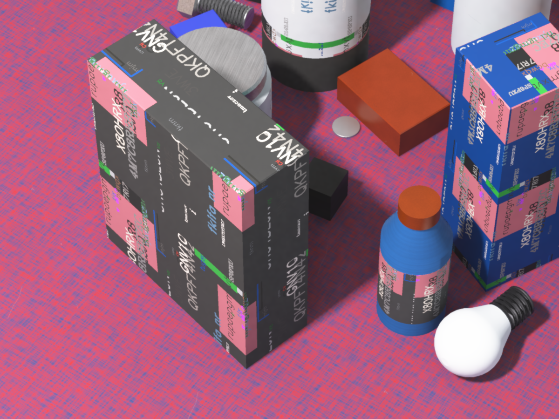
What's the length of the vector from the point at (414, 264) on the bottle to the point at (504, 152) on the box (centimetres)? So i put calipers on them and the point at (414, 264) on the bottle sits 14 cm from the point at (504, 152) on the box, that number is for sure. 14
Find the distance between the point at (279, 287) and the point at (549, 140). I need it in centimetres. 29
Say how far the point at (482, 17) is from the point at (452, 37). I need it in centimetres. 9
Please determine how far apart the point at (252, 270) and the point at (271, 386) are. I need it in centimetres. 16
